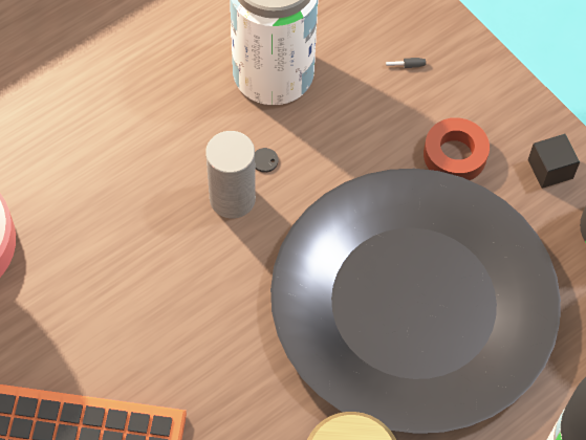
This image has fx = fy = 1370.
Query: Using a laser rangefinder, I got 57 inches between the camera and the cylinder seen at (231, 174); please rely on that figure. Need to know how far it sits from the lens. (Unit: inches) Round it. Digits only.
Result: 57
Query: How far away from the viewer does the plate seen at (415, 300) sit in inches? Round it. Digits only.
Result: 59
